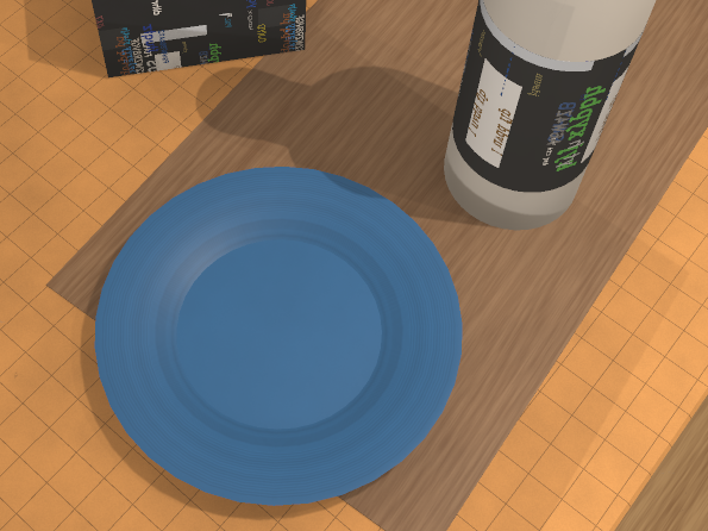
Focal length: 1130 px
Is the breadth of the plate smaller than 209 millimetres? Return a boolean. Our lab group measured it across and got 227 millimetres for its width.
False.
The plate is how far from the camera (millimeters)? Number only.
719
